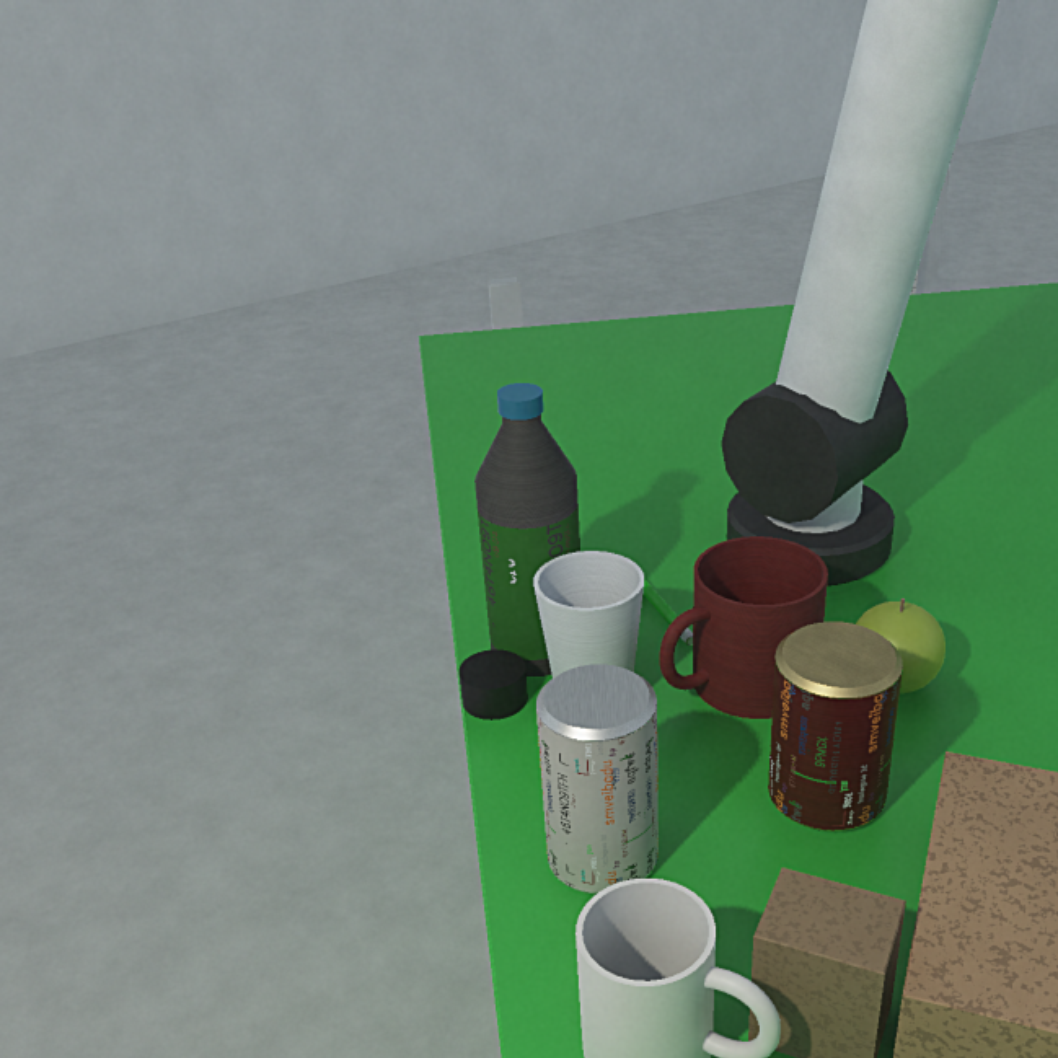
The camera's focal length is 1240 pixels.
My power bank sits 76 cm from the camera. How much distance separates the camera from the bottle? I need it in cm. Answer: ~82.6 cm
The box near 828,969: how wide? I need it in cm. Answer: ~6.6 cm
